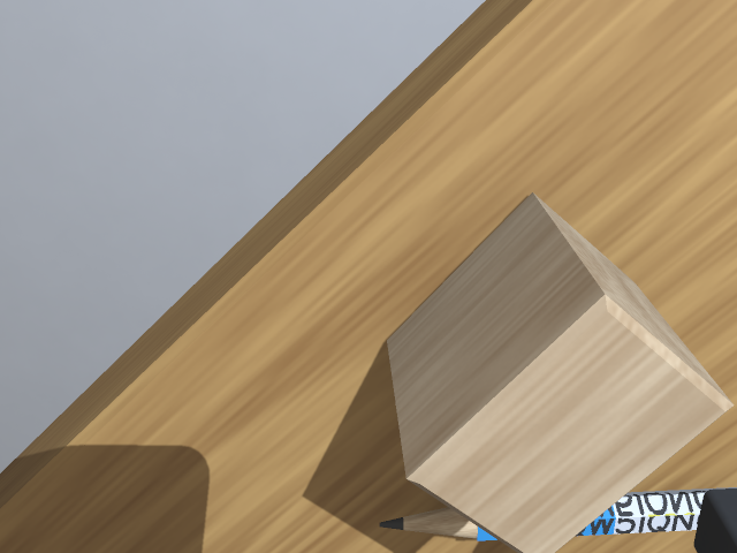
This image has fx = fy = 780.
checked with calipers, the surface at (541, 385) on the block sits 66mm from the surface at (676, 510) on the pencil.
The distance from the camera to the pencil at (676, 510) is 137mm.
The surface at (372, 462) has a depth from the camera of 137mm.
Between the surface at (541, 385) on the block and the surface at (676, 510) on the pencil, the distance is 66mm.
